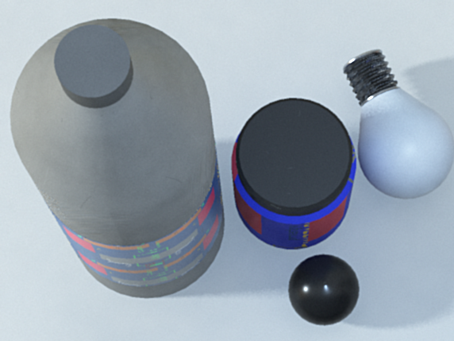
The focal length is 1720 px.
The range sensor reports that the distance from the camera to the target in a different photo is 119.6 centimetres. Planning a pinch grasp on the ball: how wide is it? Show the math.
Distance from the camera ~ 94.7 cm
Edge pixels: (288, 290), (359, 290)
Size in the image = 359 - 288 = 71 px
Real size = distance from the camera * size in the image / focal length = 94.7 * 71 / 1720 = 3.9 cm
